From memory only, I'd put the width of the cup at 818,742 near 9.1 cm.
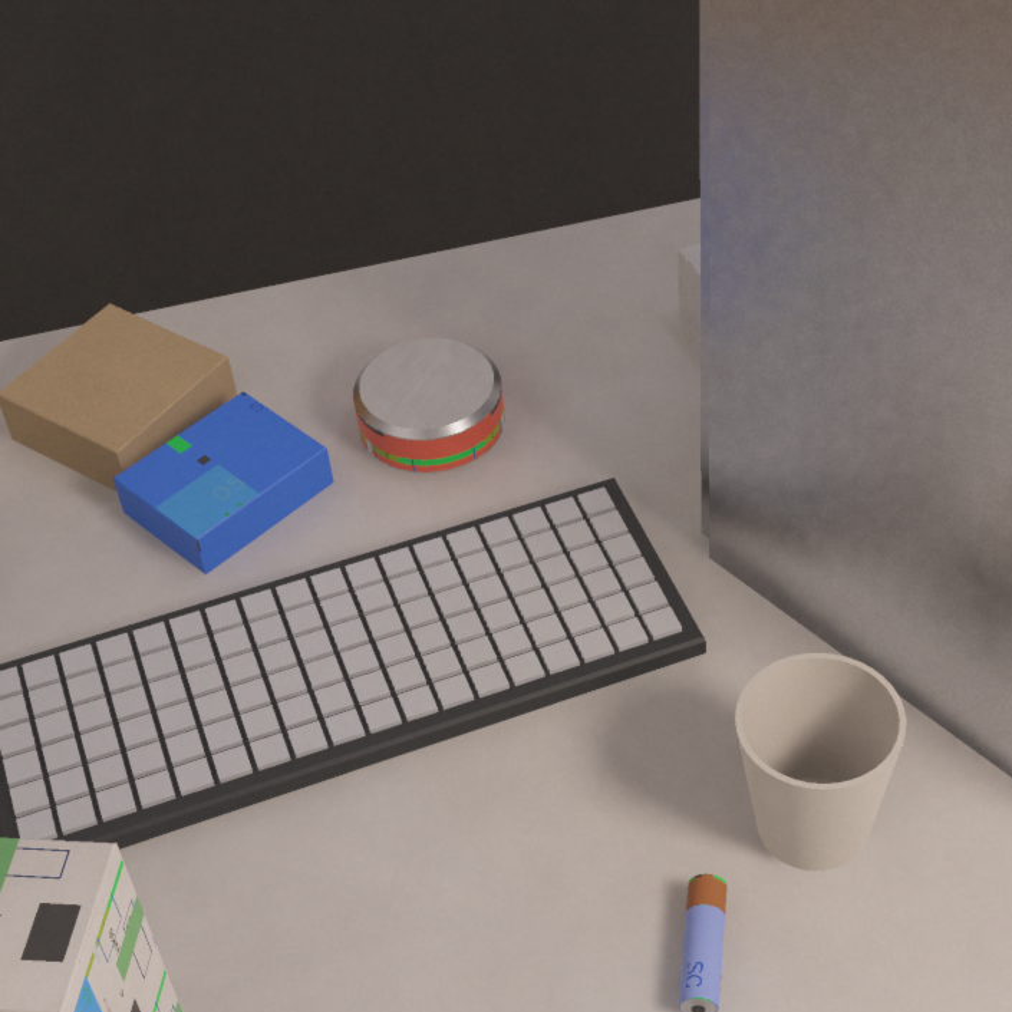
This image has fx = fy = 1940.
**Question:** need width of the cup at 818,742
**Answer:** Approximately 7.2 cm

